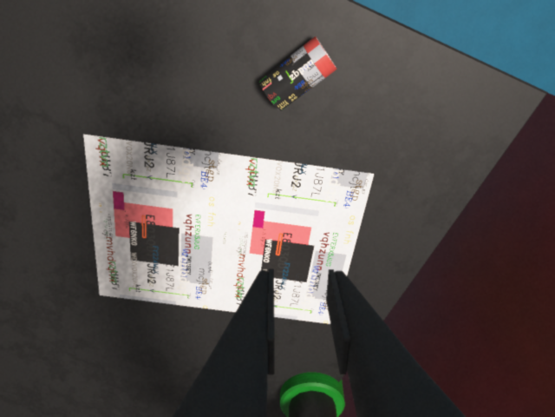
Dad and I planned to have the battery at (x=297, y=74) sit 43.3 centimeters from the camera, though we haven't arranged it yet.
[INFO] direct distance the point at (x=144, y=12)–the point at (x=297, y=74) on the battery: 14.5 centimeters
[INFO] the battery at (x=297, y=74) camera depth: 34.4 centimeters
